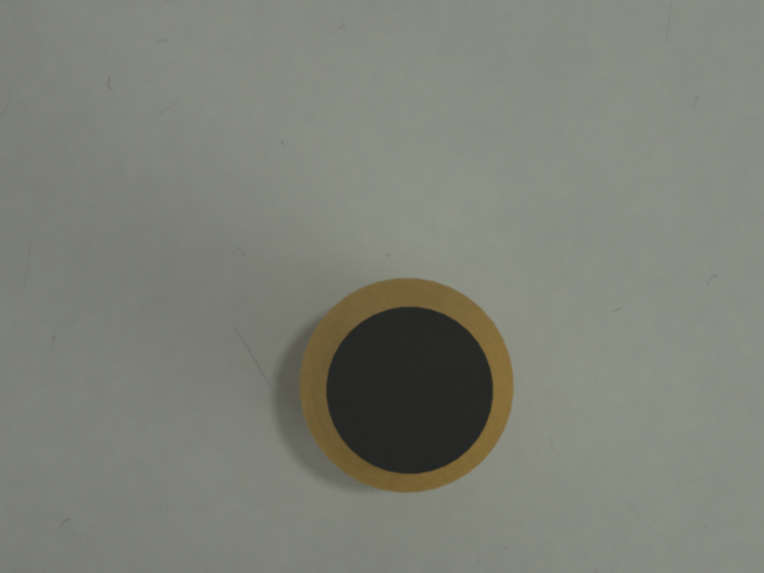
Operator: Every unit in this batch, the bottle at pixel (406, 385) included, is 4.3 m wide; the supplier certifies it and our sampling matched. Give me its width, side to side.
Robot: It looks closer to 4.3 cm, so I'd double-check that 4.3 m.
